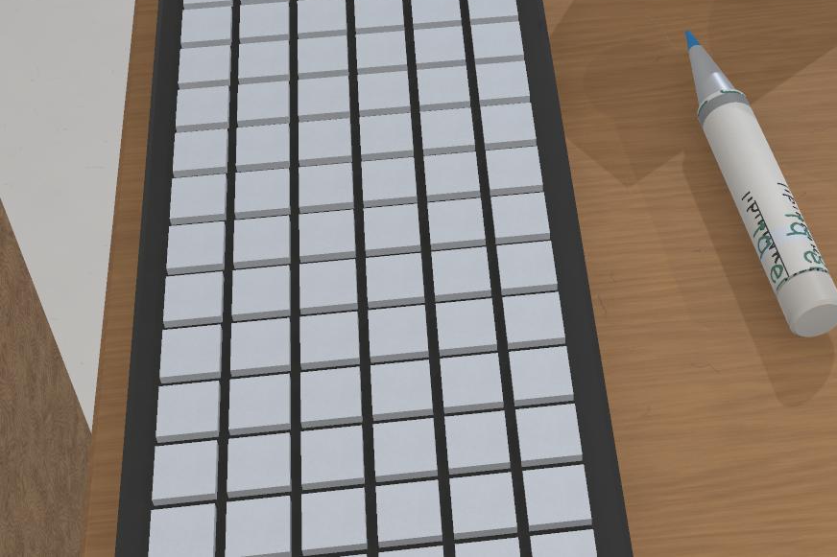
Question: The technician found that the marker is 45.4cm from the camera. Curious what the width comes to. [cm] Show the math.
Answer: Distance from the camera = 45.4 cm (from the question)
Opposite edges: (731, 193), (779, 170)
Span in pixels = √((779 - 731)² + (193 - 170)²) = 53 px
Focal length ≈ 1630 px
Physical span = distance from the camera · span in pixels / focal length = 45.4 · 53 / 1630 = 1.5 cm
